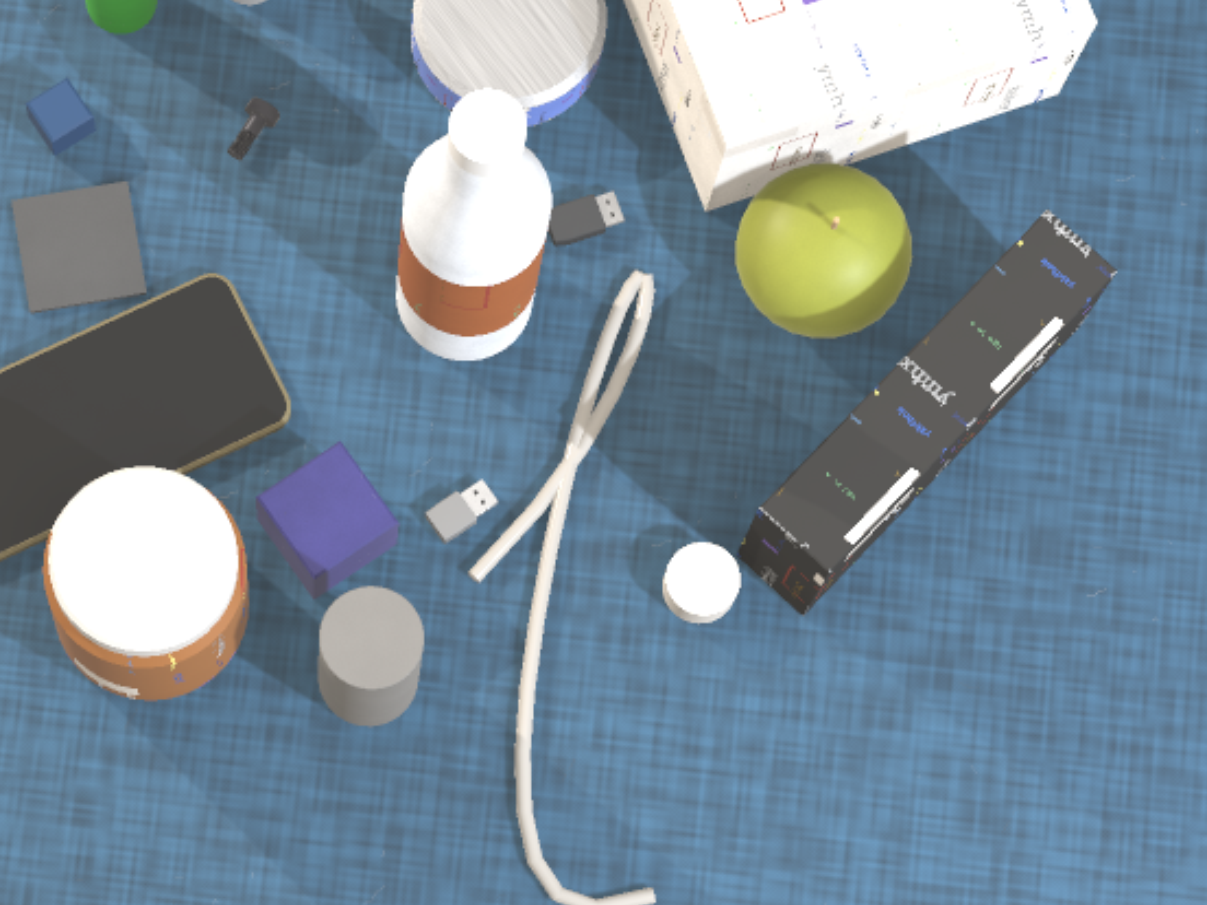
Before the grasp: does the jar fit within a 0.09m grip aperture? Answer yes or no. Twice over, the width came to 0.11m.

No

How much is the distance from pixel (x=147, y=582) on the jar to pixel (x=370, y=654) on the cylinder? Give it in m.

0.13

